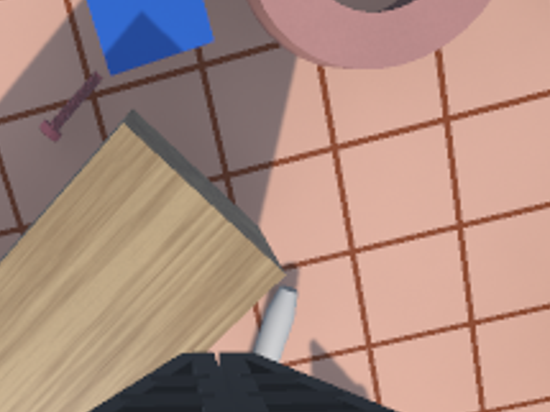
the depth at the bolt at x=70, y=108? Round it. 0.17m
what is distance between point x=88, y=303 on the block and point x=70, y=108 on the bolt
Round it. 0.05m
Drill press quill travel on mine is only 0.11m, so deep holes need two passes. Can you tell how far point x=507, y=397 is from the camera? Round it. 0.21m
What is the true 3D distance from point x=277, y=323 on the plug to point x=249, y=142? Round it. 0.05m
